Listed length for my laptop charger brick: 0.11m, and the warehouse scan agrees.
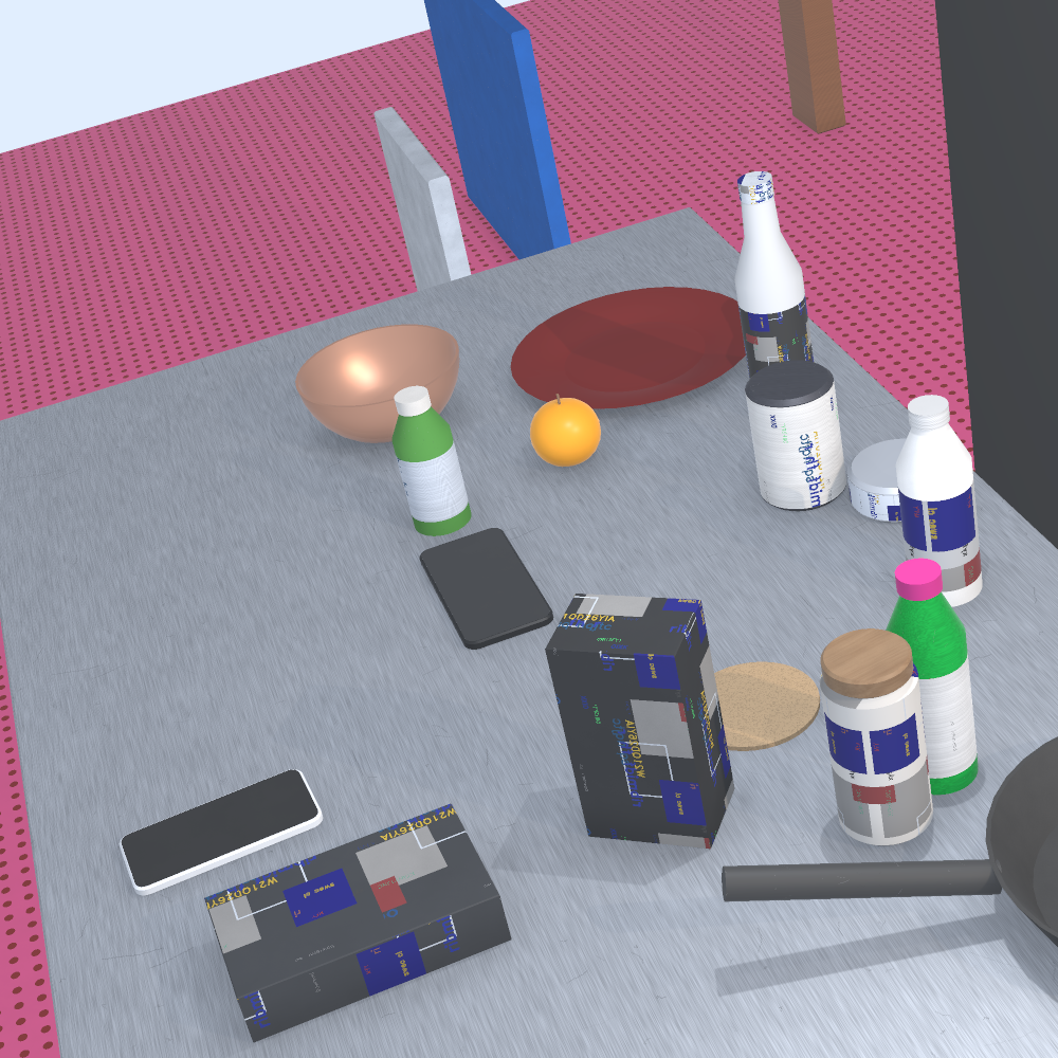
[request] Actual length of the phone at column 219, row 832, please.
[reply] About 0.14m.
